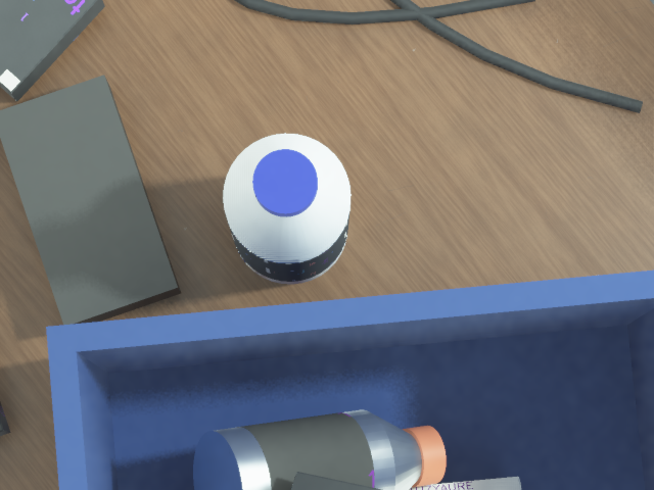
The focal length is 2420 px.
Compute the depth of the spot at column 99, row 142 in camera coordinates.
1253 mm
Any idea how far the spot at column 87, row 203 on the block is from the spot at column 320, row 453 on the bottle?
189 mm
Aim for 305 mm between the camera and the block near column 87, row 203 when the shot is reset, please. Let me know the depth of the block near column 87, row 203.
1250 mm
